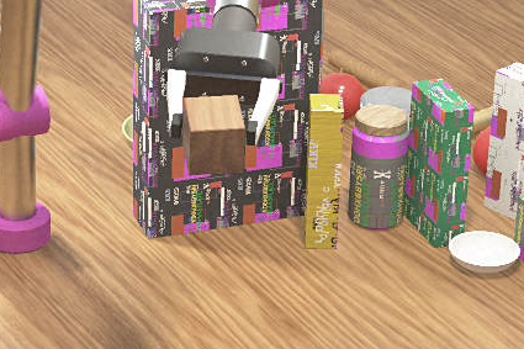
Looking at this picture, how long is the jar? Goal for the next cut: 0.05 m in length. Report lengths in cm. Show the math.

Distance ≈ 217.7 cm
Endpoints: (374, 229), (382, 105)
Size in the image = √((382 - 374)² + (229 - 105)²) = 124 px
Focal length ≈ 1870 px
True size = distance · size in the image / focal length = 217.7 · 124 / 1870 = 14.4 cm
